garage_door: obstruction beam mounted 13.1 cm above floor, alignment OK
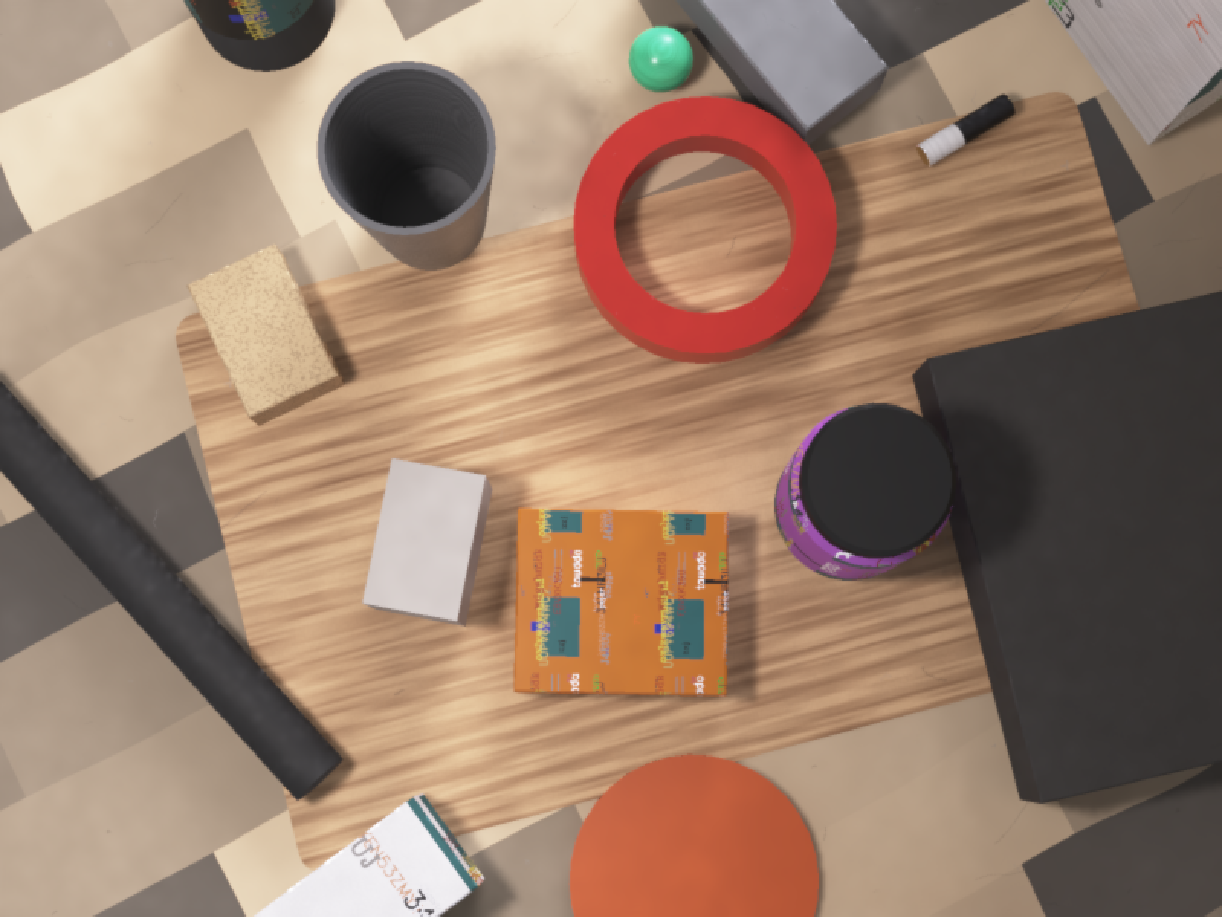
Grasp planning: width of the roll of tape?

10.8 cm

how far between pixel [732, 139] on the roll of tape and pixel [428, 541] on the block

21.2 cm

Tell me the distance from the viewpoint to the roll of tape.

81.4 cm

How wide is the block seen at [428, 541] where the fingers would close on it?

4.1 cm

